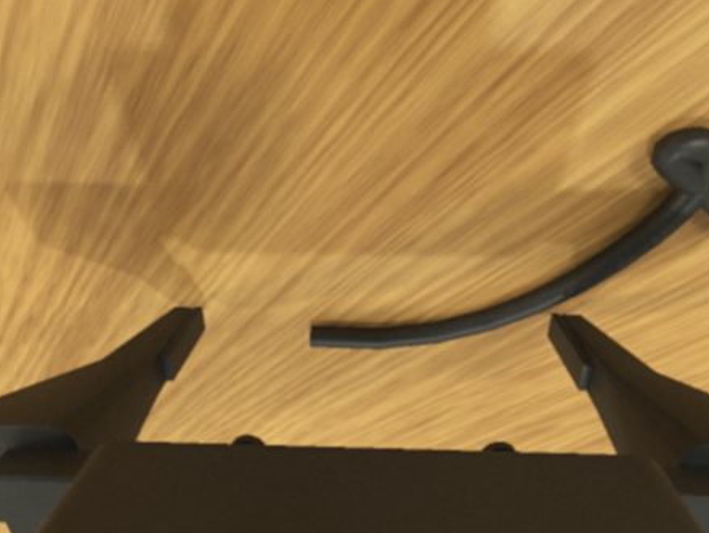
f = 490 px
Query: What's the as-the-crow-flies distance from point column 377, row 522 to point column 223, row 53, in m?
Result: 0.071
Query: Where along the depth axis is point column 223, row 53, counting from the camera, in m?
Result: 0.079
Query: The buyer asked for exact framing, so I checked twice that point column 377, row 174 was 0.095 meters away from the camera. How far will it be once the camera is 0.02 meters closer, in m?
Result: 0.075
